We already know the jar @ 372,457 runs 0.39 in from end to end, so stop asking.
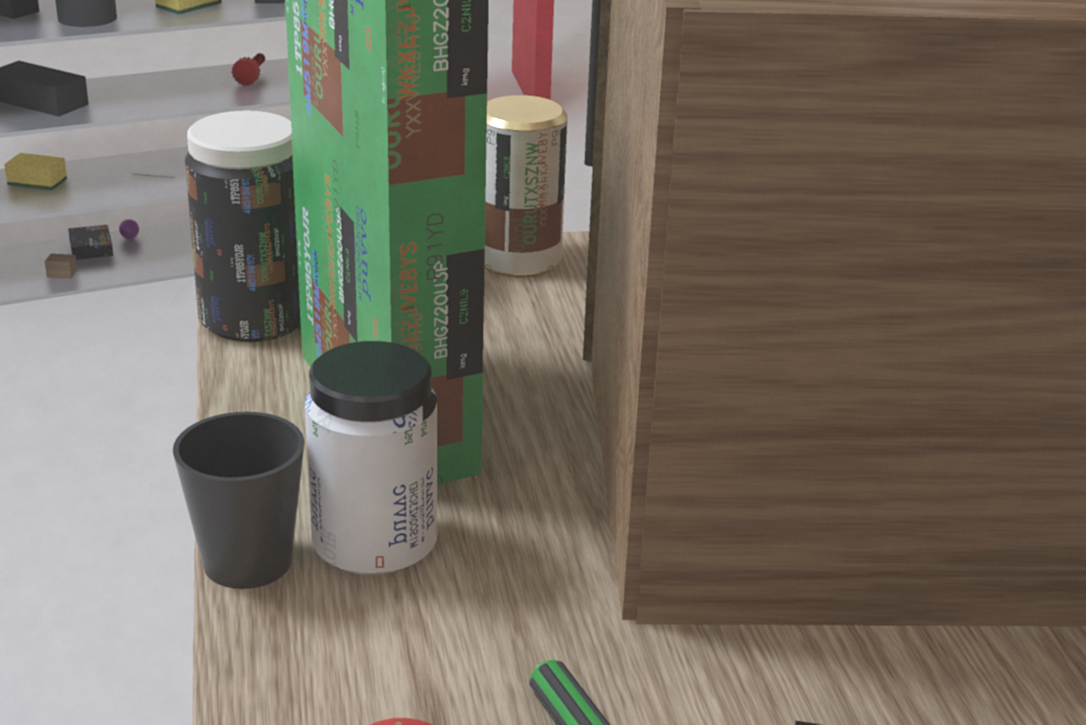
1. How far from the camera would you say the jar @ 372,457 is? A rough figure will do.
Approximately 31 in.
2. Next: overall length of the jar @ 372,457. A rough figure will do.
0.39 in can't be right. It looks like about 5 in.
